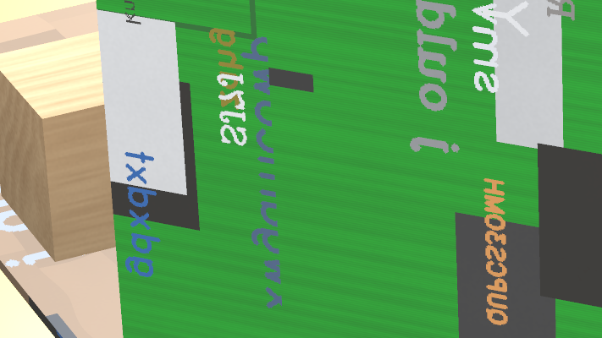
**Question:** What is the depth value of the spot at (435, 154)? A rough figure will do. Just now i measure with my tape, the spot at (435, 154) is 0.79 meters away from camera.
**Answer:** 0.79 meters.

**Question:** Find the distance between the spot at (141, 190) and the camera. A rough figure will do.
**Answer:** 0.83 meters.

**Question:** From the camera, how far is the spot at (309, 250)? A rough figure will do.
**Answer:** 0.82 meters.

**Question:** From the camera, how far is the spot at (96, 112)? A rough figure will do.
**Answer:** 1.02 meters.

